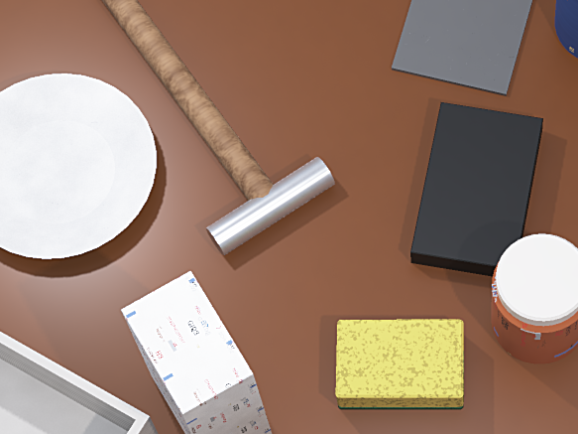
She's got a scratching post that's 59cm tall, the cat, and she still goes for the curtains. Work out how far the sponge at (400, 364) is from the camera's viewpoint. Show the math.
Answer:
True size: about 10.1 cm
Endpoints: (336, 364), (463, 364)
Apparent size = 463 - 336 = 127 px
Focal length: about 2070 px
Depth = focal length * true size / apparent size = 2070 * 10.1 / 127 = 164.6 cm
